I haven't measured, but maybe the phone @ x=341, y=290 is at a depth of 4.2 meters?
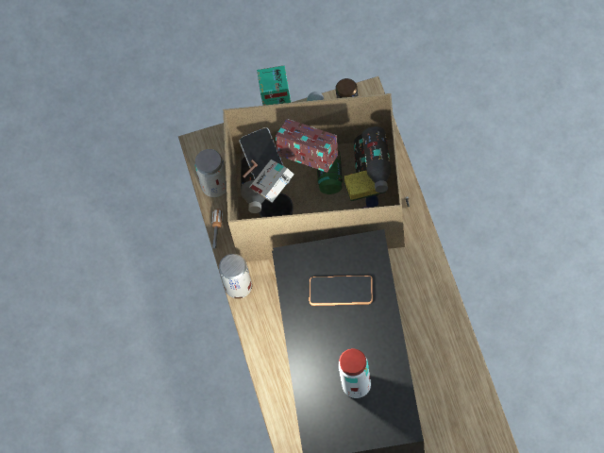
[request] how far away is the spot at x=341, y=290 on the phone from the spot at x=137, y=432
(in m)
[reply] 1.3 meters
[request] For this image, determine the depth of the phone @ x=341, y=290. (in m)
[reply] 3.83 meters
